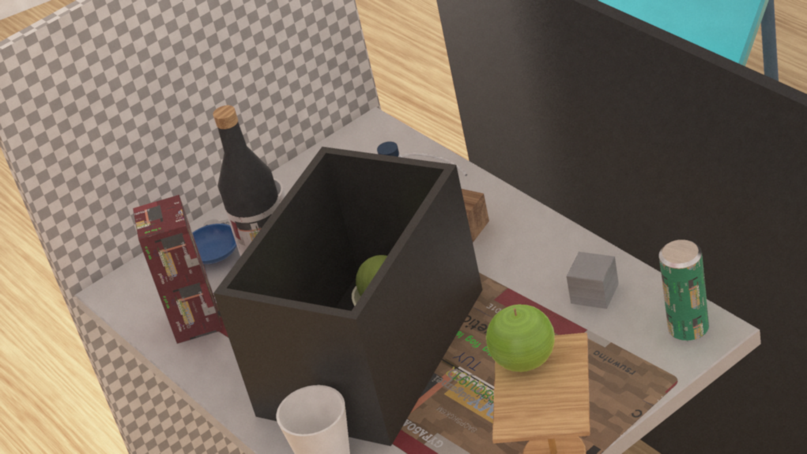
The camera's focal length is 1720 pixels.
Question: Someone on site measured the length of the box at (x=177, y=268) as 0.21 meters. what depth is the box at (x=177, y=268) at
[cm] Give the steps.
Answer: Actual size ≈ 21.0 cm (as stated)
Edges: (153, 202), (199, 336)
Size in pixels = √((199 - 153)² + (336 - 202)²) = 142 px
Depth = focal length × actual size / size in pixels = 1720 × 21.0 / 142 = 254.4 cm
